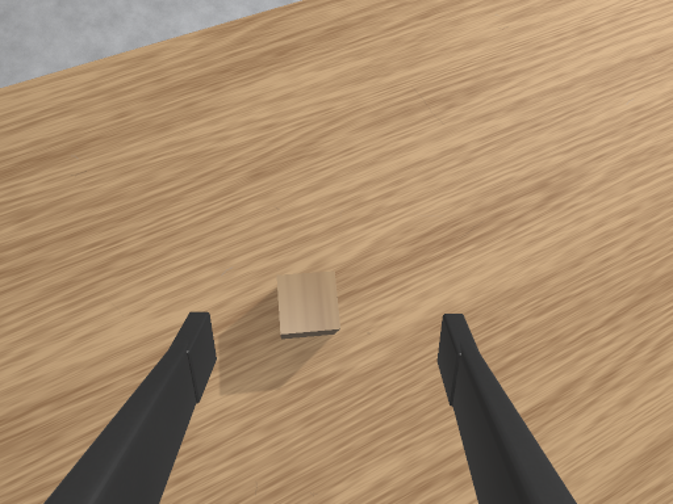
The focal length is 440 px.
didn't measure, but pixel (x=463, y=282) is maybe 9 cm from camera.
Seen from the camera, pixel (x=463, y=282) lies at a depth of 26 cm.
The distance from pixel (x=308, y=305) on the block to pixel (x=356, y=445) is 8 cm.
